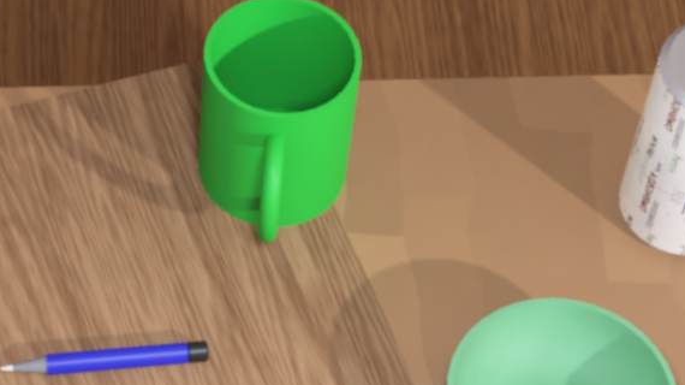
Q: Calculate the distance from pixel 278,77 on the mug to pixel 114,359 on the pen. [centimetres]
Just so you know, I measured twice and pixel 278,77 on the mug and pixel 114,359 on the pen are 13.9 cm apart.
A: 13.9
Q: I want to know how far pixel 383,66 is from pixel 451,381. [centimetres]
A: 103.5
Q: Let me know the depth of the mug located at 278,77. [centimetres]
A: 96.8
